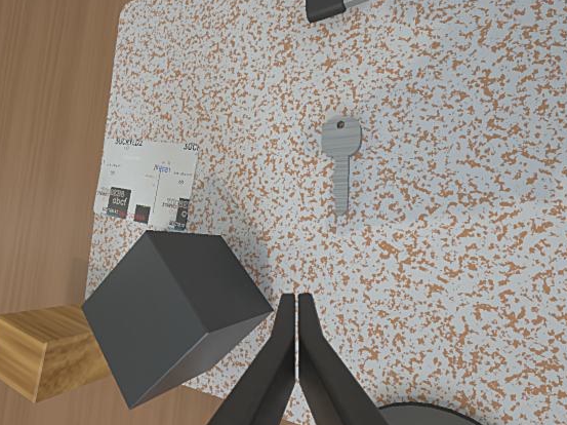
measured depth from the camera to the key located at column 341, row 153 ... 16 cm
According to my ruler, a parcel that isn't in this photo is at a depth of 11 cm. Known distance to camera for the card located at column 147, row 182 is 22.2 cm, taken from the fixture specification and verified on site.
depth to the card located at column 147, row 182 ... 22.2 cm
